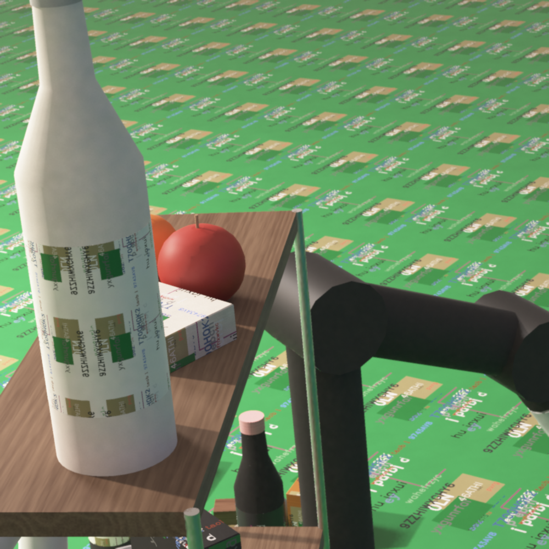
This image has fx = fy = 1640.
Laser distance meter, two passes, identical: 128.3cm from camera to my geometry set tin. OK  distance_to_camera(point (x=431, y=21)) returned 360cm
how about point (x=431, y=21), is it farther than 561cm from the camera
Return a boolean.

false

